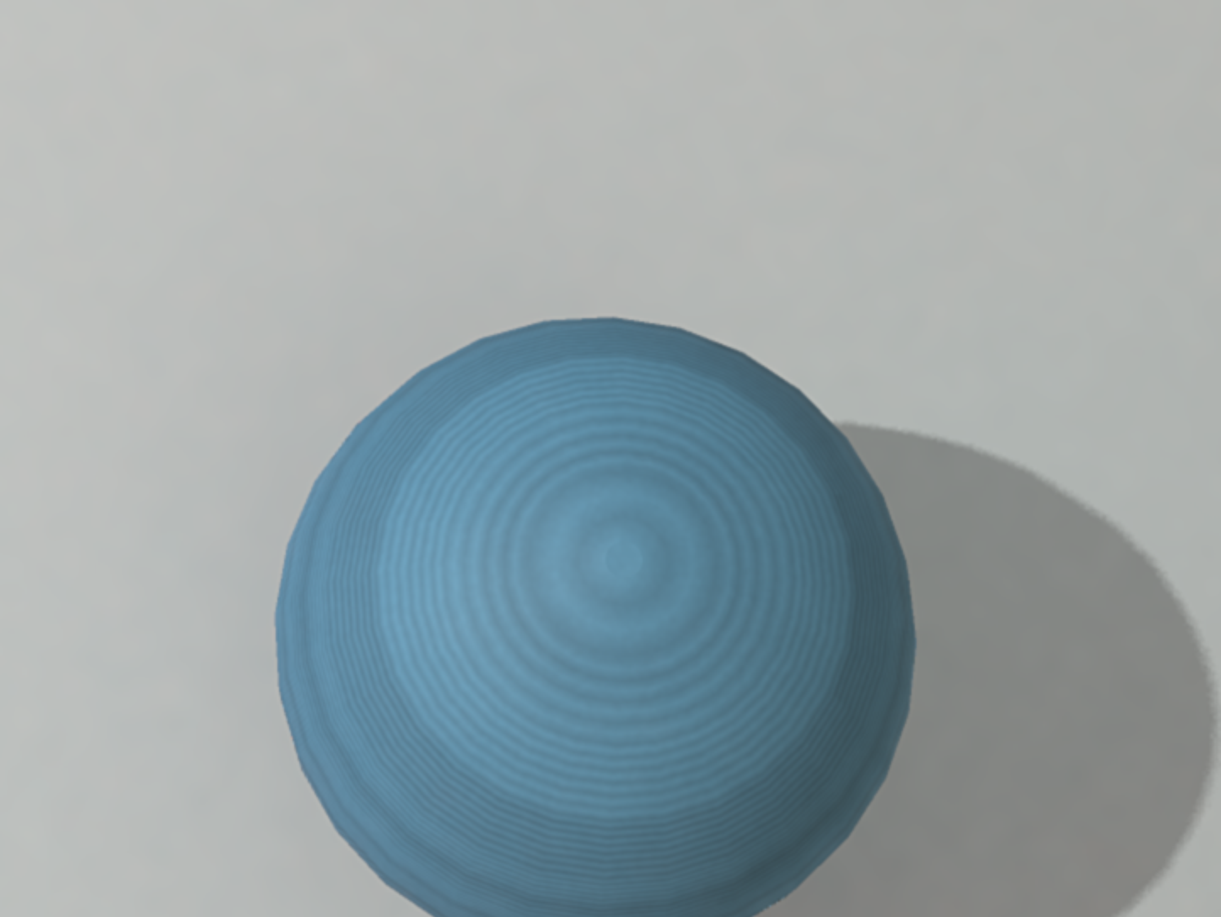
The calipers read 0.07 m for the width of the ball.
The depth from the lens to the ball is 0.27 m.
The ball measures 0.07 m across.
